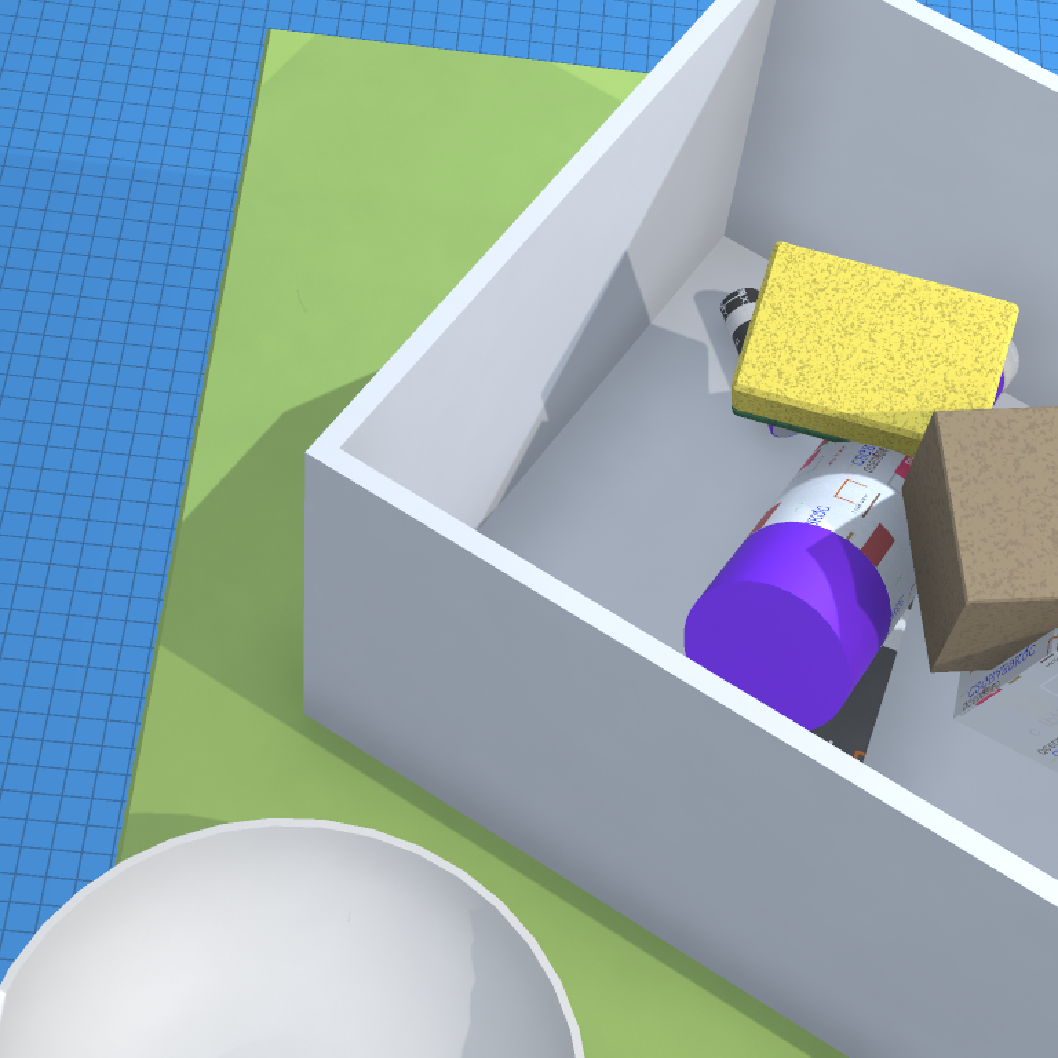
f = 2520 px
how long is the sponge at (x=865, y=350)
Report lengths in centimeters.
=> 9 cm or so.
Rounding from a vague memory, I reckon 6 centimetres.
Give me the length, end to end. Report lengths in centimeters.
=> Maybe 9 cm.
